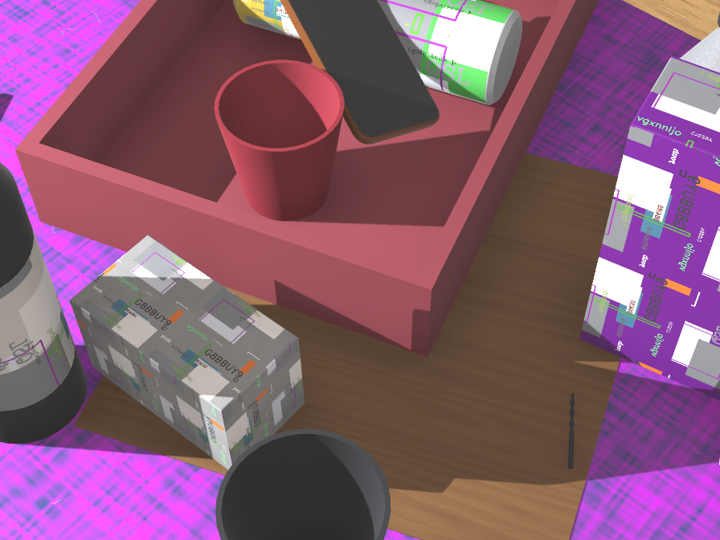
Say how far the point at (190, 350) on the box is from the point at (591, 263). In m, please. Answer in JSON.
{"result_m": 0.299}
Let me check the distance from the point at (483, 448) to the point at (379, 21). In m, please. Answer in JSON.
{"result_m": 0.334}
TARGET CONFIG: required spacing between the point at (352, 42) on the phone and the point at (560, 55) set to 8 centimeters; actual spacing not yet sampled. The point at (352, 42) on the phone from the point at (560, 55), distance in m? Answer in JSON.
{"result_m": 0.166}
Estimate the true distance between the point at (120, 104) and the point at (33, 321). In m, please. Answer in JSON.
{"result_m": 0.267}
